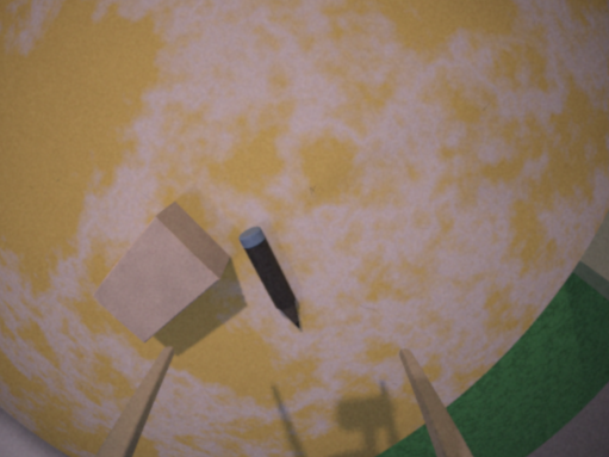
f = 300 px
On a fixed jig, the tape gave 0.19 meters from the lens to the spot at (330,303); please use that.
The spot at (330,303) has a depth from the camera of 0.19 meters.
